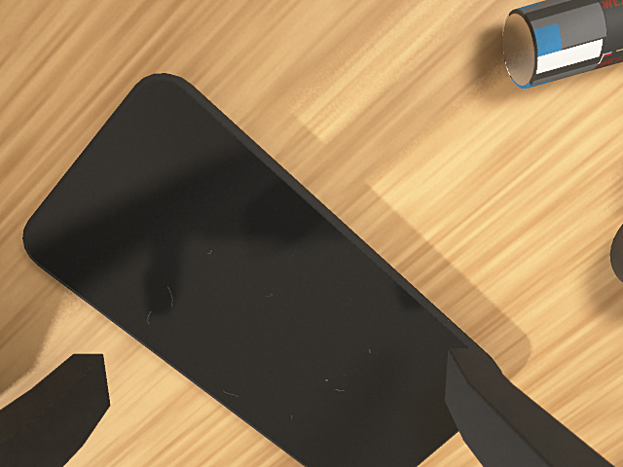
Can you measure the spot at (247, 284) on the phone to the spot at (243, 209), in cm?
2.4 centimetres
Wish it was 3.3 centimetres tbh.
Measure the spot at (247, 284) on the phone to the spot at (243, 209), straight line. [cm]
2.4 centimetres
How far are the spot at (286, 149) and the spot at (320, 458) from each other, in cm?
10.8 centimetres
